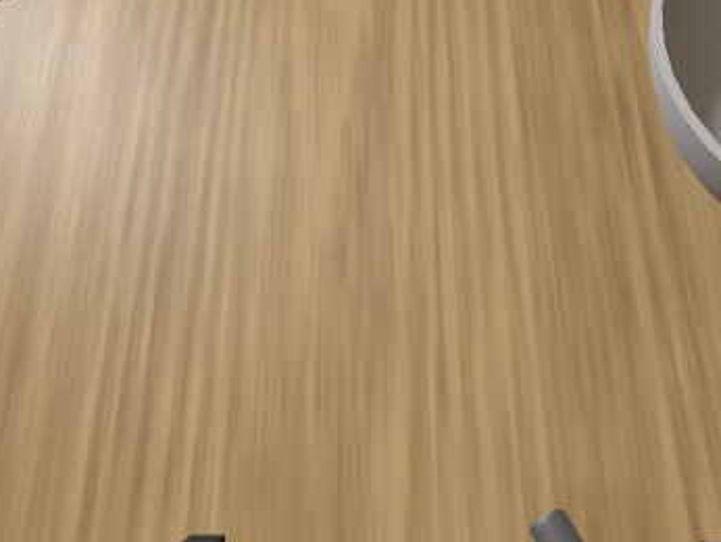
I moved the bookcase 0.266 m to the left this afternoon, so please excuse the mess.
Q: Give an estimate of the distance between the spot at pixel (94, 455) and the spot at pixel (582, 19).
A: ~0.234 m
